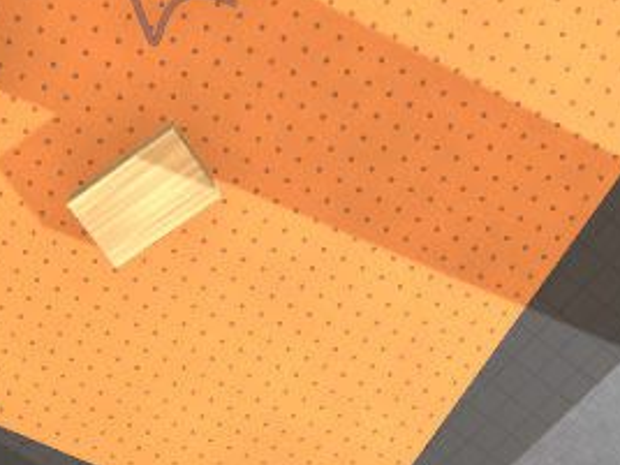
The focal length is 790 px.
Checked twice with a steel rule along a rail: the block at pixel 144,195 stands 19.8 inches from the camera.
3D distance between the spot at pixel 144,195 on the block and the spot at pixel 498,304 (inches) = 10.6
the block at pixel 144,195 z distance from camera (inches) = 19.8
